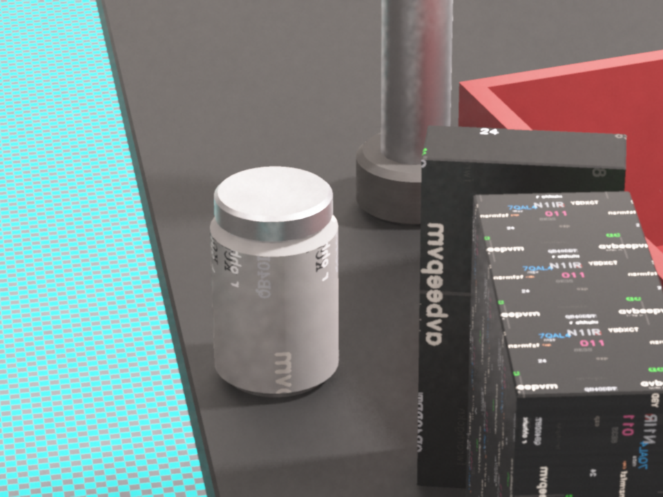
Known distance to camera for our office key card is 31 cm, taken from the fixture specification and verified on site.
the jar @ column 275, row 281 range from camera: 116.4 cm
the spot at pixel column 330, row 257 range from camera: 117.7 cm
